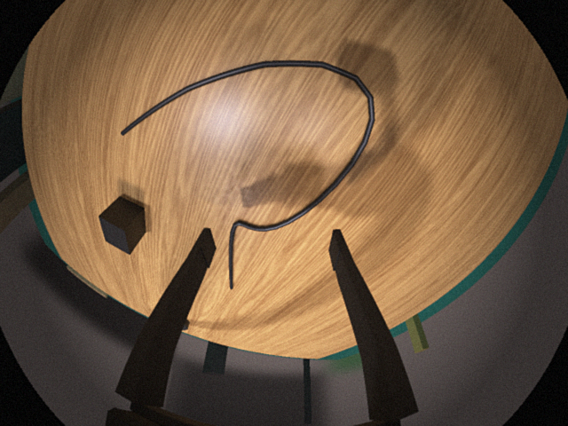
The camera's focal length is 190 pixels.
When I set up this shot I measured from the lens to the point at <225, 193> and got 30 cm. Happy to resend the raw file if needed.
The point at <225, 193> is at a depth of 30 cm.
